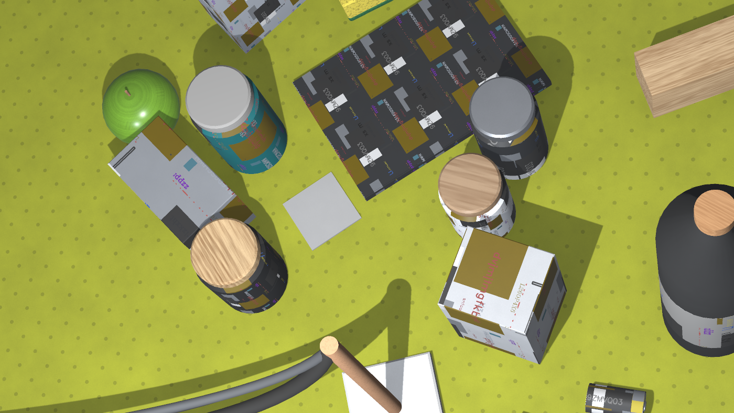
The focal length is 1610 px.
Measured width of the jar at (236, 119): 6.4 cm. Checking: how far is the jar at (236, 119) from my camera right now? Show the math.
Real size ≈ 6.4 cm (as stated)
Edge pixels: (207, 140), (264, 98)
Size in pixels = √((264 - 207)² + (140 - 98)²) = 71 px
Depth = focal length · real size / size in pixels = 1610 · 6.4 / 71 = 145.1 cm
